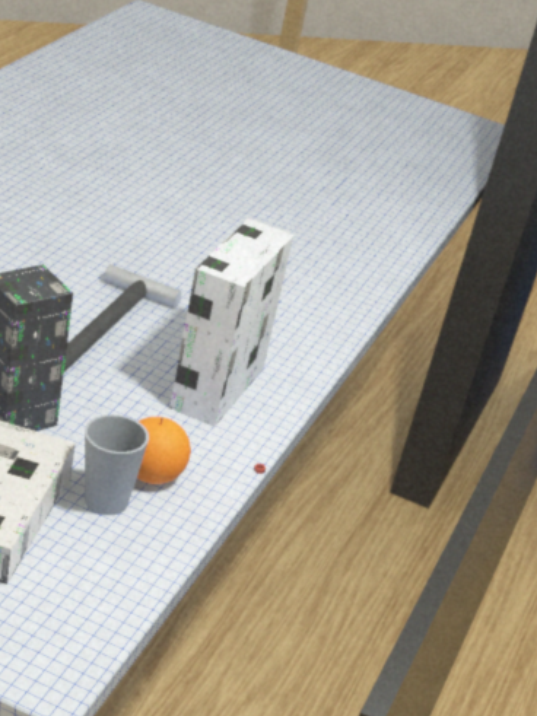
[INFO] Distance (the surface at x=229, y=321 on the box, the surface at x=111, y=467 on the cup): 25 cm
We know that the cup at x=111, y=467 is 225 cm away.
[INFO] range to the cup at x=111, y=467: 225 cm
